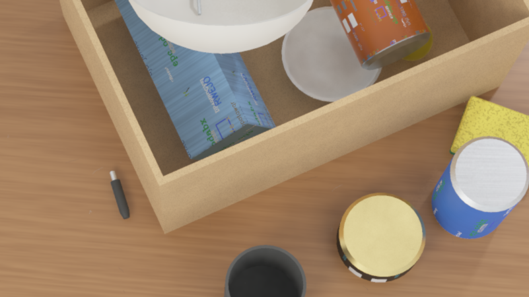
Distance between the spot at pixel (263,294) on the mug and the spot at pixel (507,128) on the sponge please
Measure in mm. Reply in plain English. ~298 millimetres
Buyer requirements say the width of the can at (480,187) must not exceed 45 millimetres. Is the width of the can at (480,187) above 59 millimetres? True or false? true
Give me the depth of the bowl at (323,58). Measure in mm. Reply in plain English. Somewhere near 1339 millimetres.
